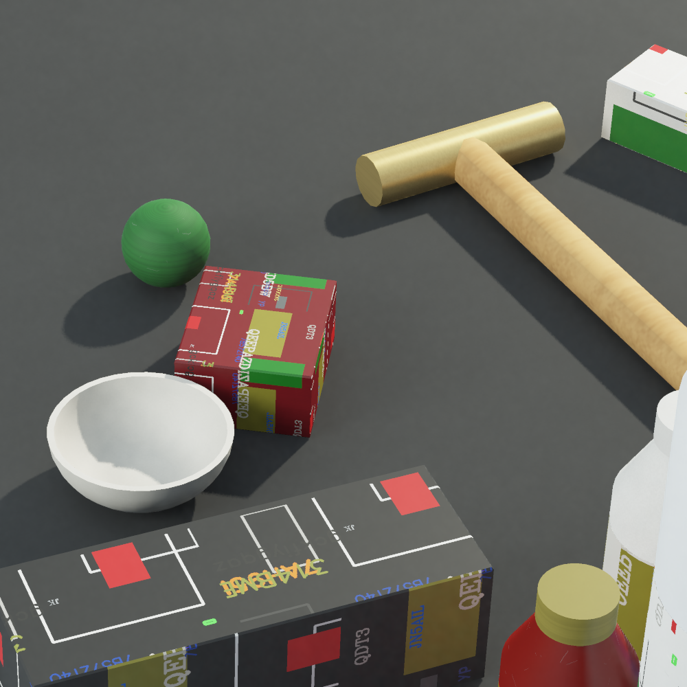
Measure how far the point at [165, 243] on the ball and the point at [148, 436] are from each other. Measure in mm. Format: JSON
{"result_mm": 113}

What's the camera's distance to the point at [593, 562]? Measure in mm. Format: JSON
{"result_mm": 1191}

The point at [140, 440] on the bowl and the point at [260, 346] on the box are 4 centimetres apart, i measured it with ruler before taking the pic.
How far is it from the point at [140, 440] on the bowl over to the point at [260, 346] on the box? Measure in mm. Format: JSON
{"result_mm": 40}

